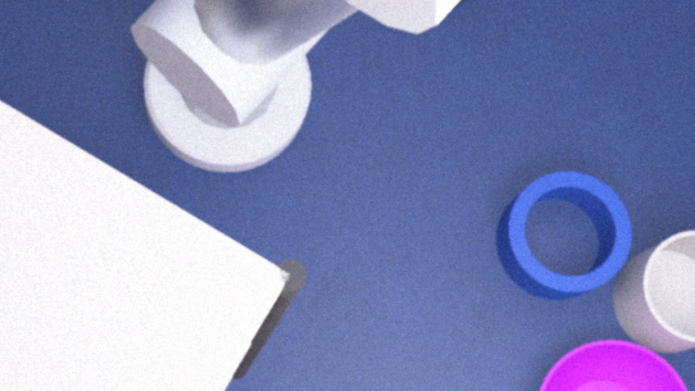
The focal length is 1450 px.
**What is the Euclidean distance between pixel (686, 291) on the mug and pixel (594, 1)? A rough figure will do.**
27cm

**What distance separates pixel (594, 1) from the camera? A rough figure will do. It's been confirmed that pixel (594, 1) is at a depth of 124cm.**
124cm

